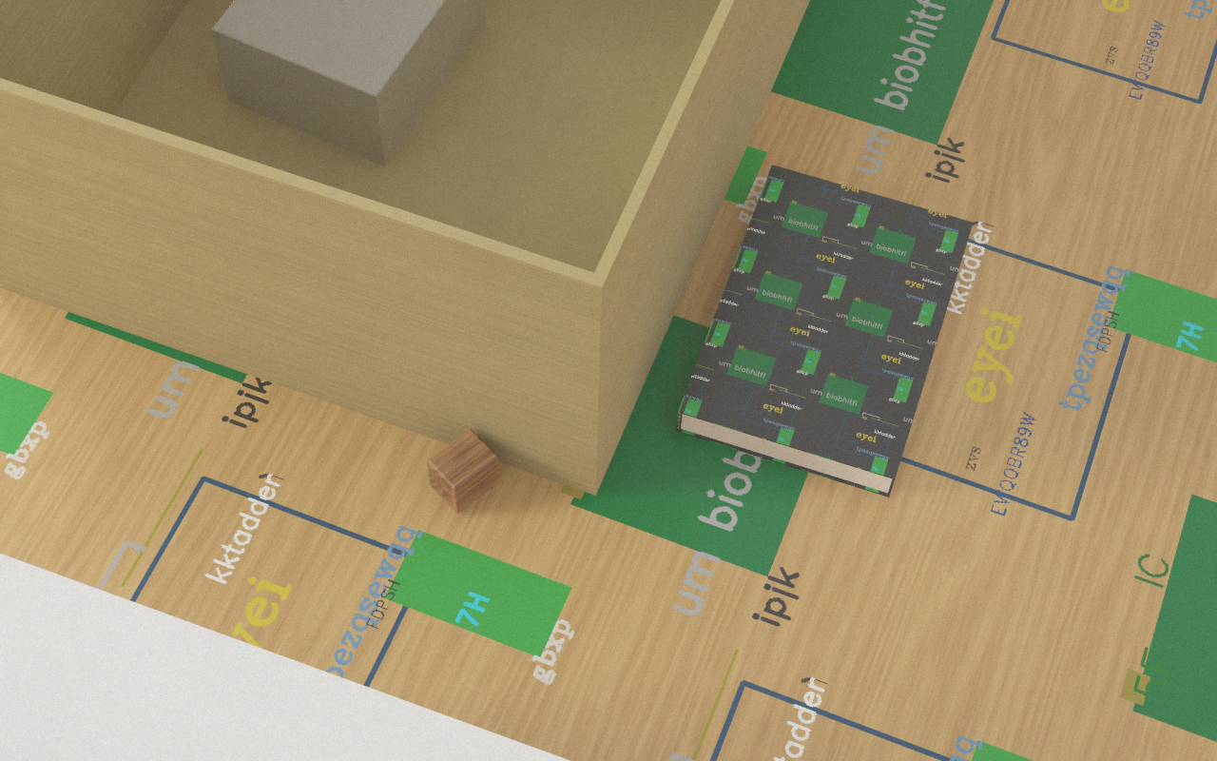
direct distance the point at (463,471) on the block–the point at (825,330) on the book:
23.7 centimetres
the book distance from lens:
114.8 centimetres
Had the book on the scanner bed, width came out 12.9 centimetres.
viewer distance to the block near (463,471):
106.9 centimetres
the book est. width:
12.9 centimetres
